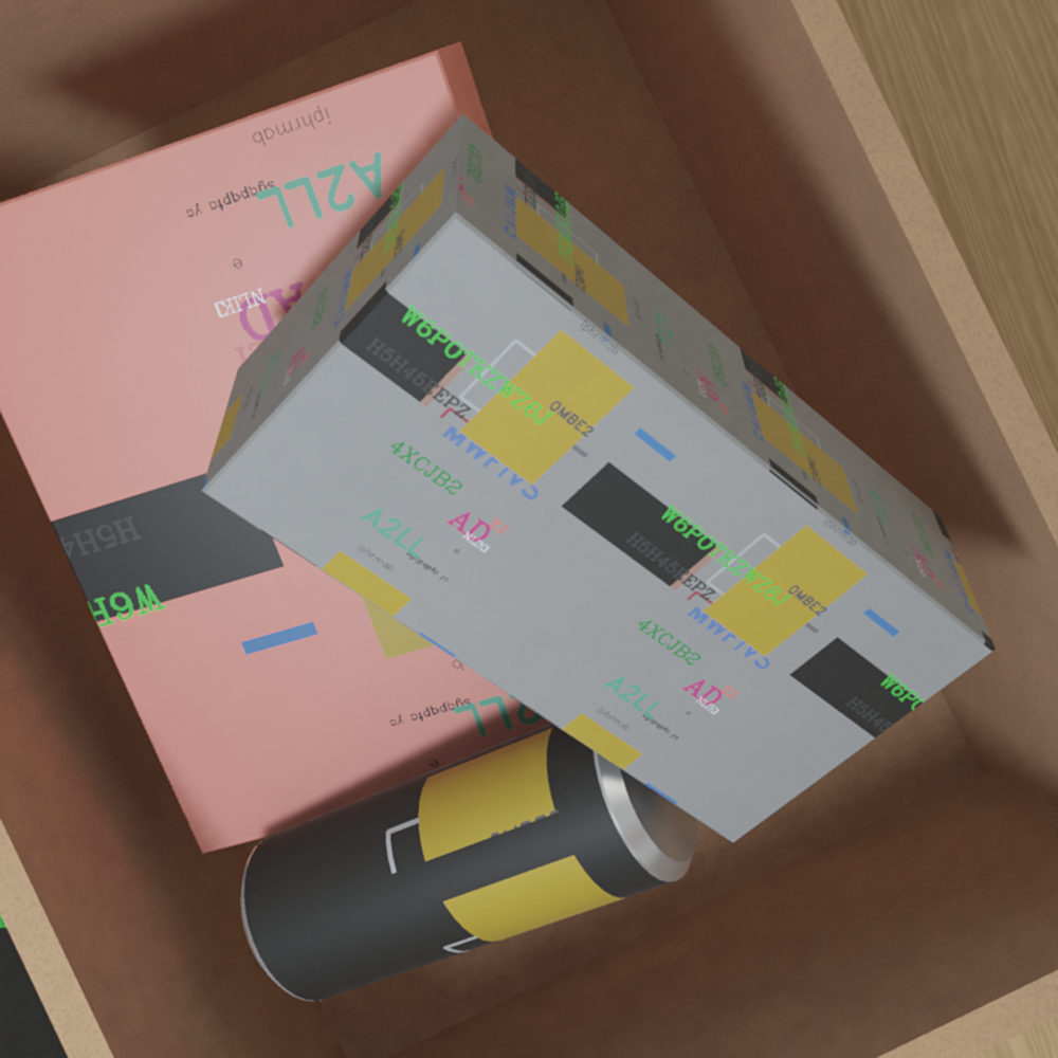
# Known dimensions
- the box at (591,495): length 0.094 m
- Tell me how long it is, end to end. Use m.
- 0.094 m
